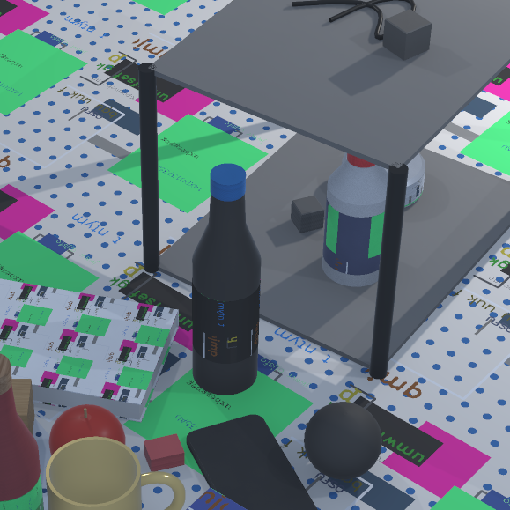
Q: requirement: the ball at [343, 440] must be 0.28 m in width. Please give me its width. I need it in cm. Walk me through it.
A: Distance from the camera ≈ 144.8 cm
Edge pixels: (304, 440), (381, 440)
Apparent span = 381 − 304 = 77 px
Focal length ≈ 1710 px
Physical span = distance from the camera × apparent span ÷ focal length = 144.8 × 77 ÷ 1710 = 6.5 cm
